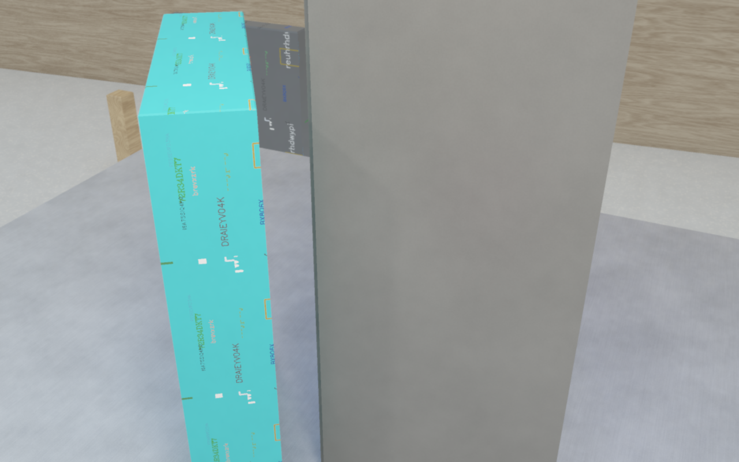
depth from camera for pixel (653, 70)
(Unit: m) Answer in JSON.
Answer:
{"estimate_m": 3.135}
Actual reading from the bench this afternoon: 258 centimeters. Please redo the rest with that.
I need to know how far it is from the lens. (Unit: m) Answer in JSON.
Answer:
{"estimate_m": 2.58}
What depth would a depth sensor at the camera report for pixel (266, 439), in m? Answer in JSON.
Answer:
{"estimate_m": 0.375}
